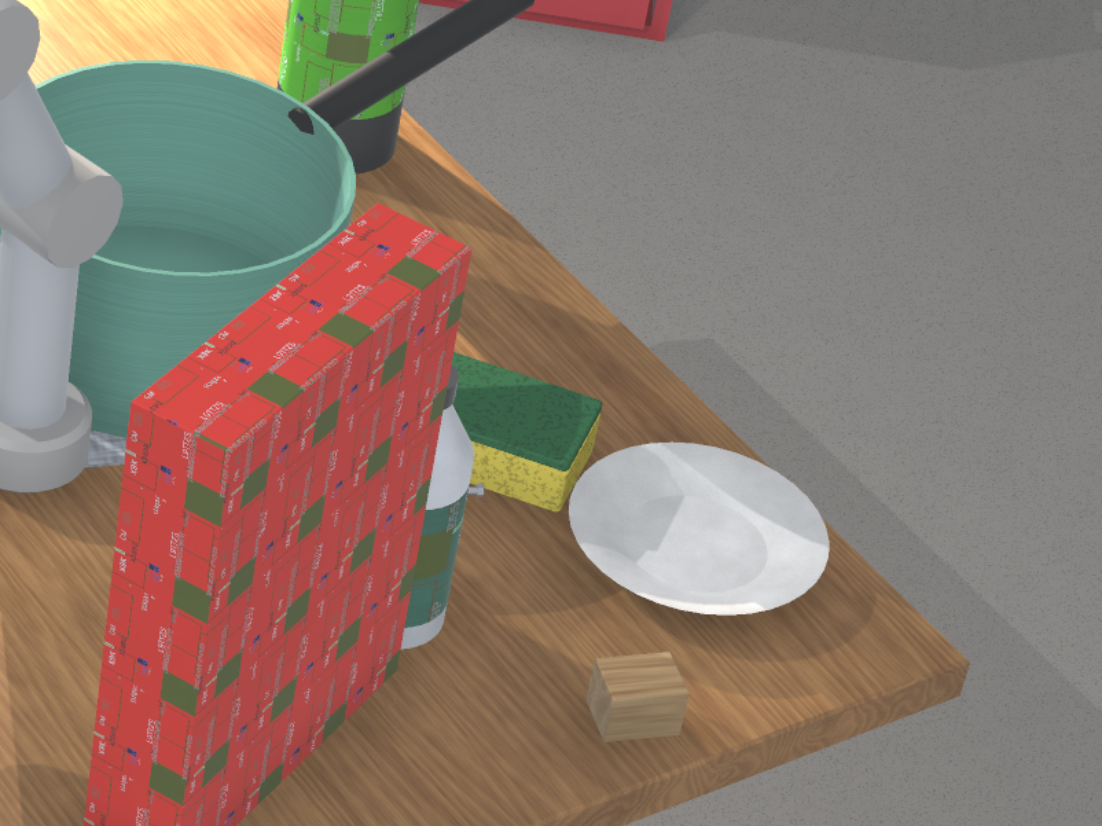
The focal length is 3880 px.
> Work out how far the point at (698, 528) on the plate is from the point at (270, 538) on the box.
41 centimetres
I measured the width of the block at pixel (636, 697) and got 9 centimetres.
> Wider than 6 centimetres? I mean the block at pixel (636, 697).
Yes
